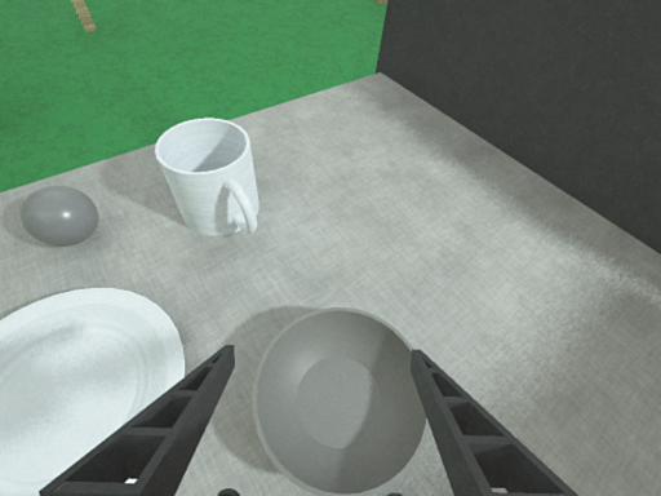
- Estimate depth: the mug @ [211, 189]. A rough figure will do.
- 11 inches.
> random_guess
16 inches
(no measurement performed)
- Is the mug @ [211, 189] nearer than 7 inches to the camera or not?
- No.
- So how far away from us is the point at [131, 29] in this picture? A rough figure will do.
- 83 inches.
